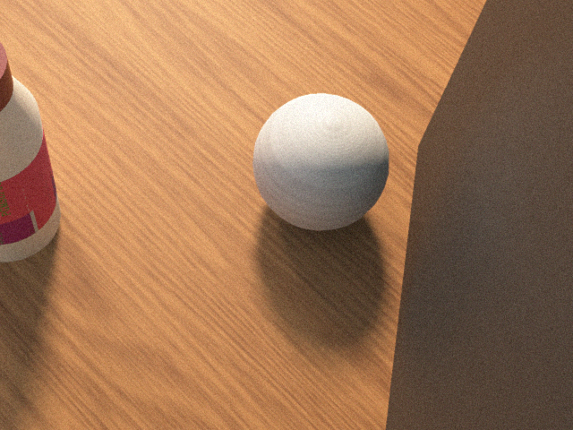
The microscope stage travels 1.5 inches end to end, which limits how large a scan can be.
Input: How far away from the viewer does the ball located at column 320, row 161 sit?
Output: 12.2 inches.
